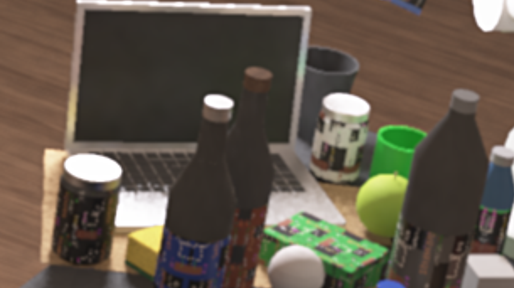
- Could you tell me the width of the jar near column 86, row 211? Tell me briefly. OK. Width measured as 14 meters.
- That 14 meters doesn't fit this picture. I'd estimate 0.07 meters.
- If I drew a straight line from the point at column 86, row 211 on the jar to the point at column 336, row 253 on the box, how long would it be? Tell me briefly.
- 0.31 meters or so.
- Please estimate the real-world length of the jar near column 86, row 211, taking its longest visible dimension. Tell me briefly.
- That's around 0.13 meters.
